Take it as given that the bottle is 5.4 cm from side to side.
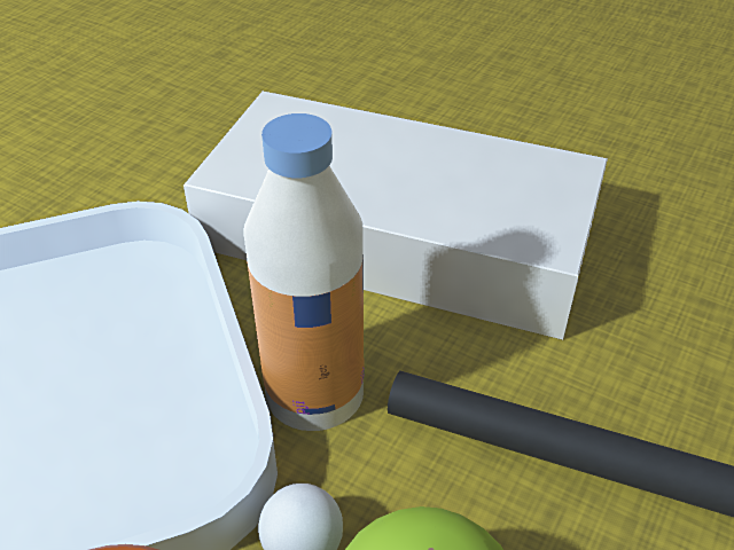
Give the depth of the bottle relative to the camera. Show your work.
Physical size ≈ 5.4 cm (given)
Opposite edges: (249, 272), (362, 272)
Apparent size = 362 - 249 = 113 px
Focal length ≈ 830 px
Distance = focal length · physical size / apparent size = 830 · 5.4 / 113 = 39.7 cm
